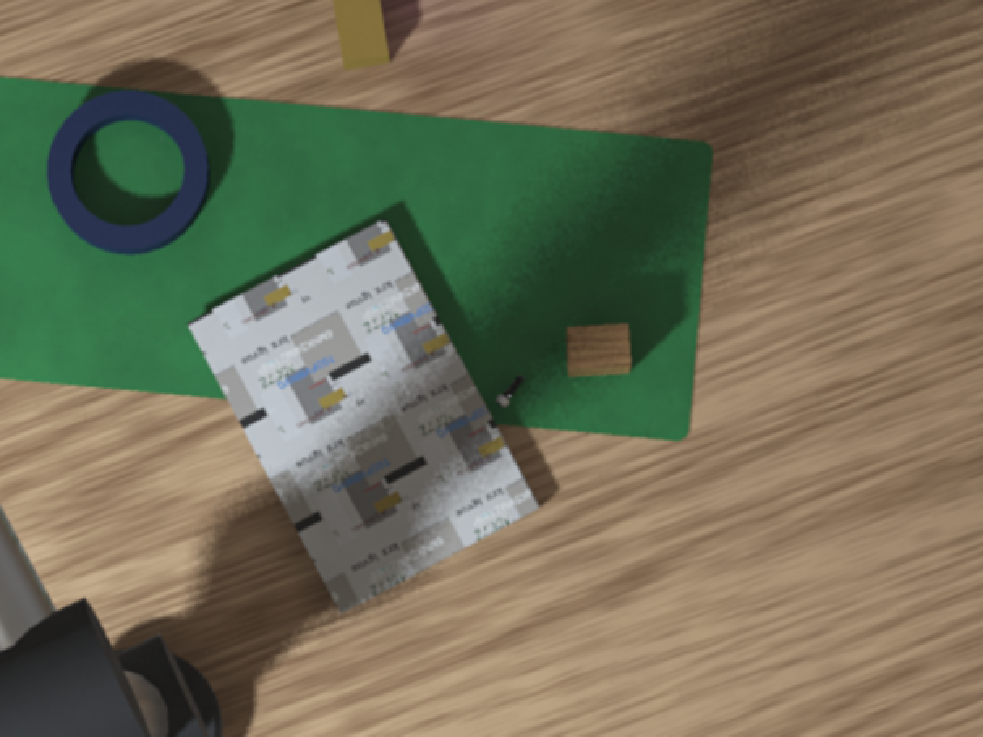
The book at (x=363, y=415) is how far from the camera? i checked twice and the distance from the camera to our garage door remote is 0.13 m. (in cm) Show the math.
Physical size ≈ 21.9 cm
Edge pixels: (286, 271), (439, 559)
Size in pixels = √((439 − 286)² + (559 − 271)²) = 326 px
Focal length ≈ 4020 px
Depth = focal length × physical size ÷ size in pixels = 4020 × 21.9 ÷ 326 = 270.1 cm
